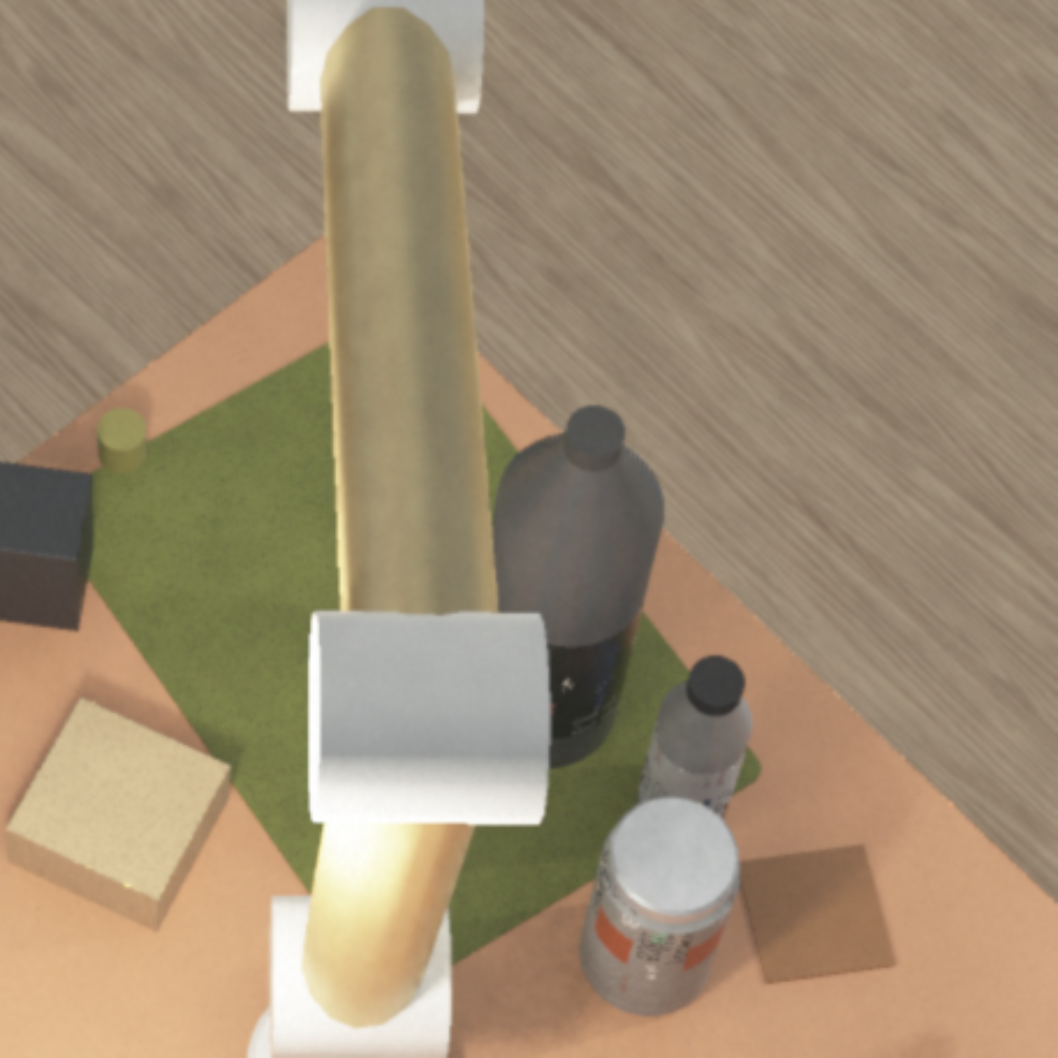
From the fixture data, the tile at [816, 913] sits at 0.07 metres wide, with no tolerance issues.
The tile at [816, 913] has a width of 0.07 metres.
